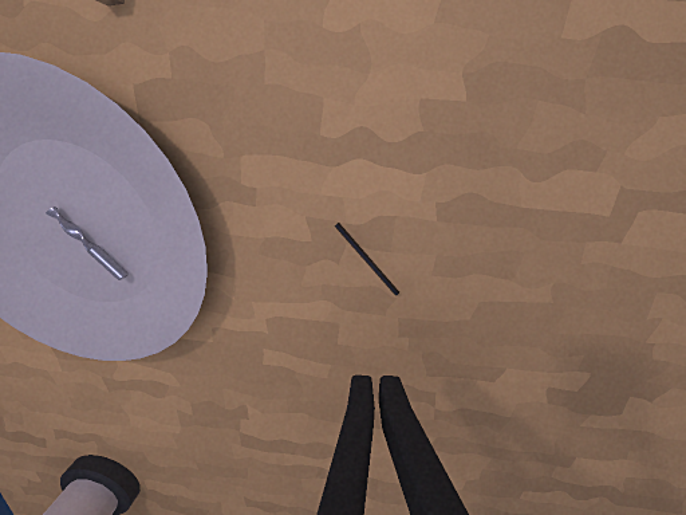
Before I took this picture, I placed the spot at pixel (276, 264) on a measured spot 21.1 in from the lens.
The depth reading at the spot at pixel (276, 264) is 21.1 in.
